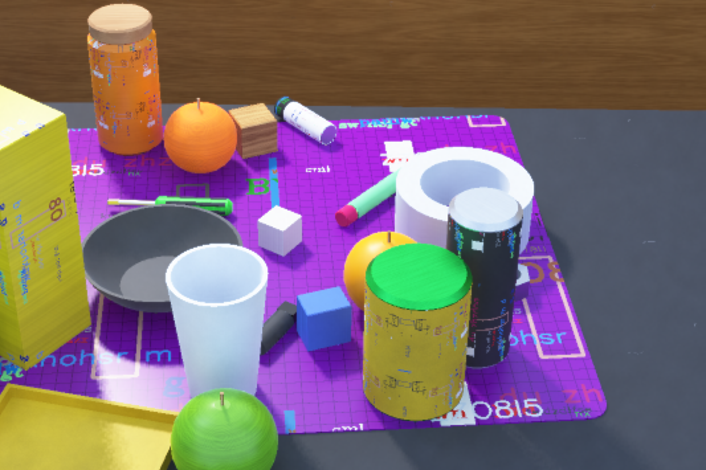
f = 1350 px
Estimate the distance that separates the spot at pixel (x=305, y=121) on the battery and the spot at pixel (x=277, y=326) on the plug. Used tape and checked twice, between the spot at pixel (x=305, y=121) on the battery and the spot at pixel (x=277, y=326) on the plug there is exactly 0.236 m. 0.236 m.
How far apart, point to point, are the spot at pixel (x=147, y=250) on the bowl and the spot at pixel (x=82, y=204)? 0.082 m.
